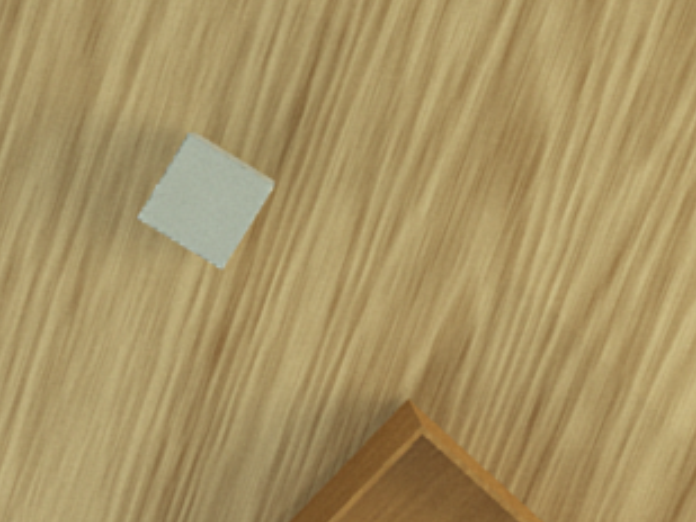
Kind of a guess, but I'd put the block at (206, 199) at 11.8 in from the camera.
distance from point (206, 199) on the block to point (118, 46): 2.7 in
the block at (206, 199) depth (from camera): 13.7 in
